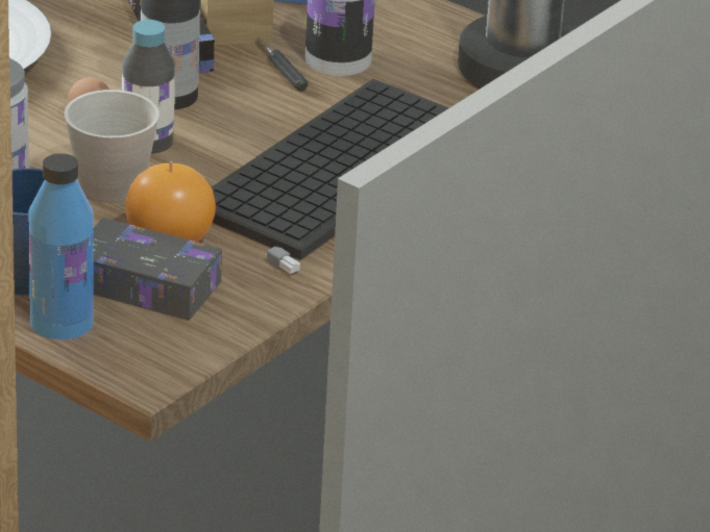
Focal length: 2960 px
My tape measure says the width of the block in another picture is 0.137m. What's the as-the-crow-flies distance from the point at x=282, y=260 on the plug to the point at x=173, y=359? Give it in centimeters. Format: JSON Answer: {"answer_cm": 17}
